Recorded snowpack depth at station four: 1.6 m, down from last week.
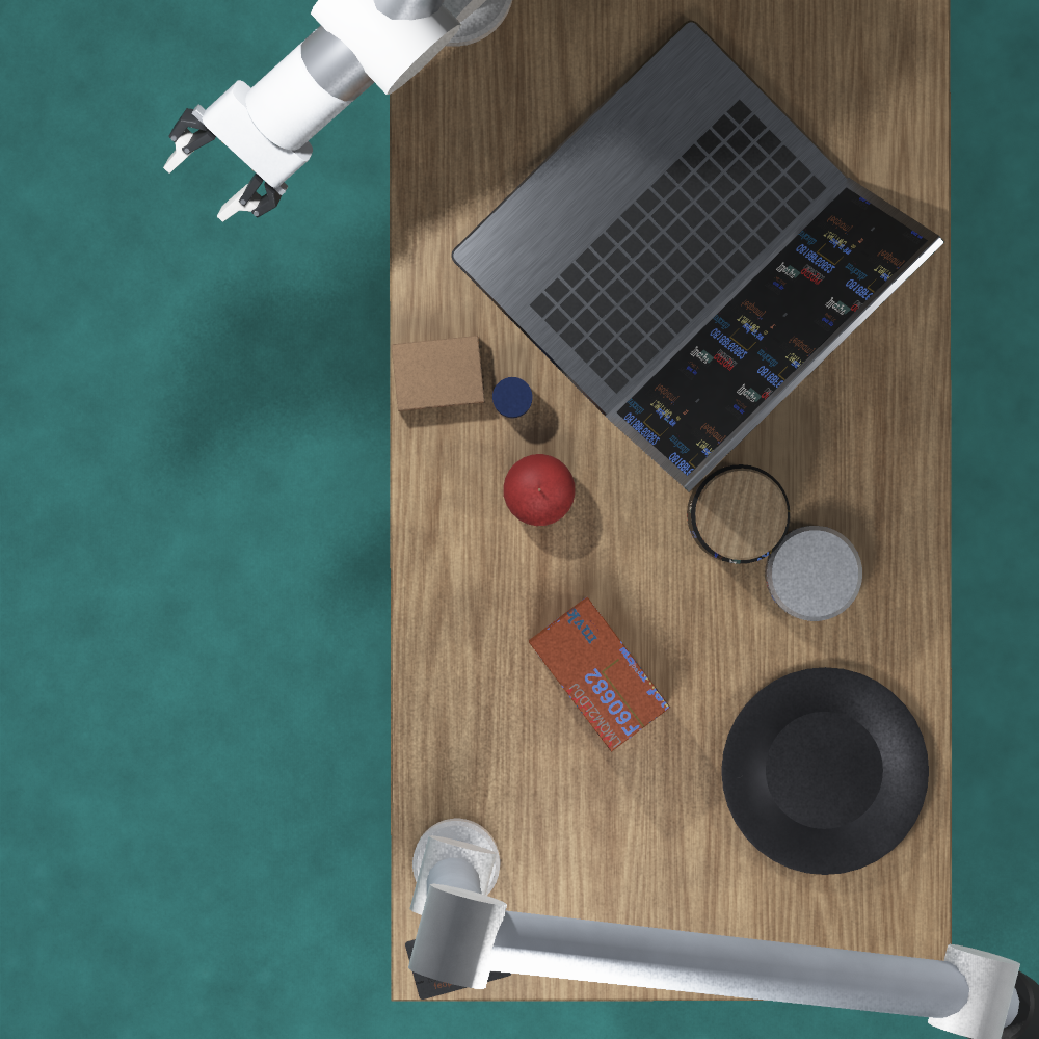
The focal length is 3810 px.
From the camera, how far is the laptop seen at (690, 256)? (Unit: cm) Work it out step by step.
True span ≈ 30.4 cm
Endpoints: (566, 375), (809, 137)
Span in the image = √((809 − 566)² + (375 − 137)²) = 340 px
Depth = focal length × true span ÷ span in the image = 3810 × 30.4 ÷ 340 = 340.7 cm
